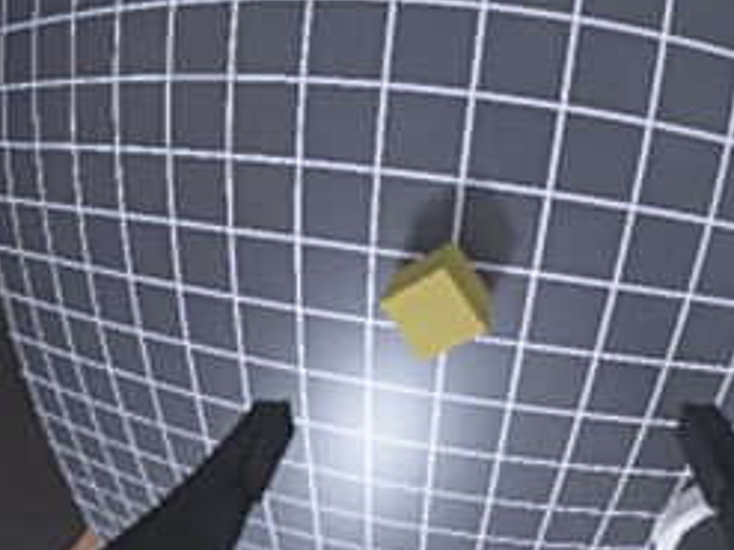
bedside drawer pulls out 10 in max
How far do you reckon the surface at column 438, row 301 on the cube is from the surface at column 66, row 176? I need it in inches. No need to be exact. 10 in
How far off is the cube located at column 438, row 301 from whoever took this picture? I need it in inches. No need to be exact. 9 in
